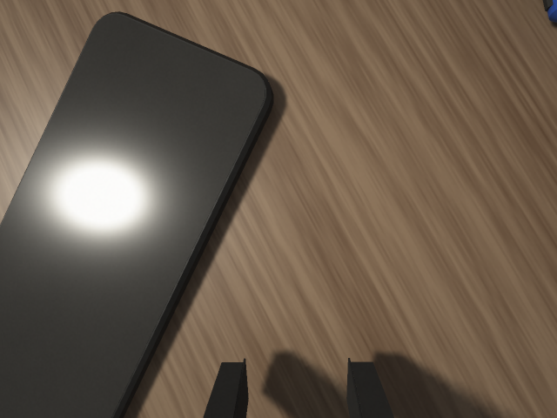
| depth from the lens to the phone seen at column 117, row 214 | 13.2 centimetres |
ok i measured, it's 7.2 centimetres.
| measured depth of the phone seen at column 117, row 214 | 7.2 centimetres |
